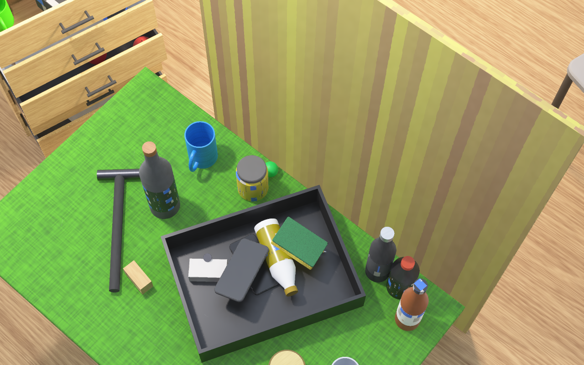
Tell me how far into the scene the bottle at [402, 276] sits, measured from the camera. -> 2.06 metres
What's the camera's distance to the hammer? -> 2.22 metres
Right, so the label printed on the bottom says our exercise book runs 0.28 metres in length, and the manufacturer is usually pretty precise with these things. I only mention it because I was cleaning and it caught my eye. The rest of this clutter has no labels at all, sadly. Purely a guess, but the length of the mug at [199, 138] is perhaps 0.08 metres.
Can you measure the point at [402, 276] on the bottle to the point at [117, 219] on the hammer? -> 0.7 metres
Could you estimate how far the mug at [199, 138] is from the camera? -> 2.32 metres
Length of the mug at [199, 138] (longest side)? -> 0.12 metres
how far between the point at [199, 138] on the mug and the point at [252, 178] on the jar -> 0.22 metres
